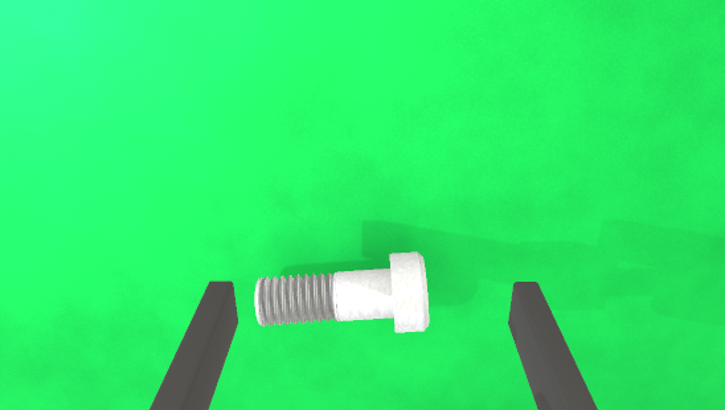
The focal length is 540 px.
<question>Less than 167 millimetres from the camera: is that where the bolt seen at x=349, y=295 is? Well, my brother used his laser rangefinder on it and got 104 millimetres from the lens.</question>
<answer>yes</answer>
